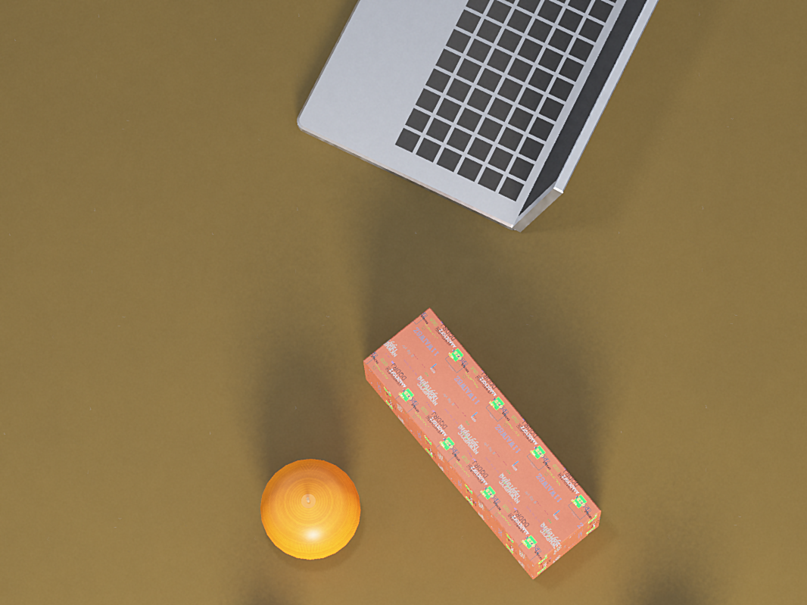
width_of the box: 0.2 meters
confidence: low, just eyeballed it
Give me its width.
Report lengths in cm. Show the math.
Distance from the camera ~ 295.7 cm
Edges: (444, 473), (518, 411)
Size in the image = sqrt((518 - 444)**2 + (473 - 411)**2) = 97 px
Focal length ~ 3710 px
Real size = distance from the camera * size in the image / focal length = 295.7 * 97 / 3710 = 7.7 cm
